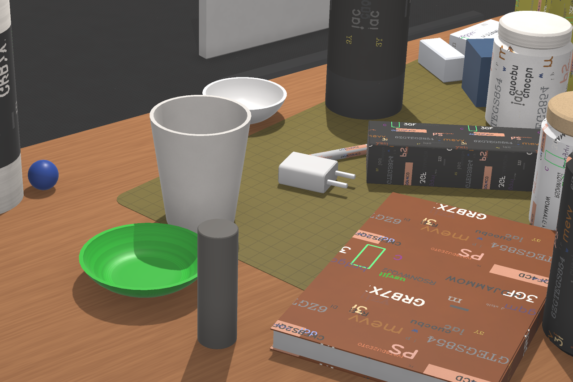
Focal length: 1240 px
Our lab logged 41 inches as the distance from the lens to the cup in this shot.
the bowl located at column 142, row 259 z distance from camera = 41 inches.
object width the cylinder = 1 inch.
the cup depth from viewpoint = 41 inches.
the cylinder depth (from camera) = 36 inches.
